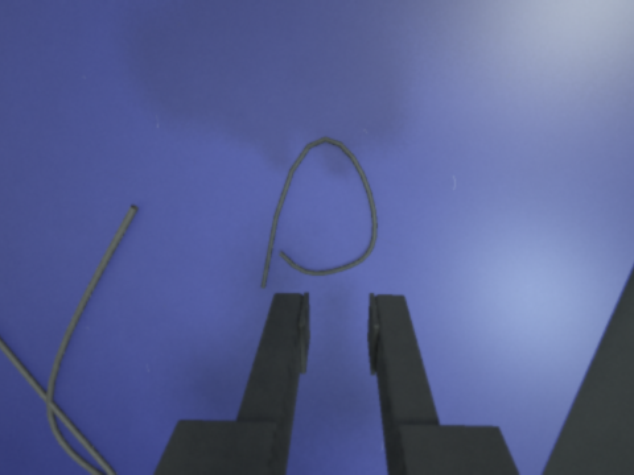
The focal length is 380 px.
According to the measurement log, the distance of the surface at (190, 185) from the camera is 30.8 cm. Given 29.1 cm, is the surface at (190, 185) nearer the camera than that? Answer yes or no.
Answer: no
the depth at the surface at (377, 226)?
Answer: 27.2 cm
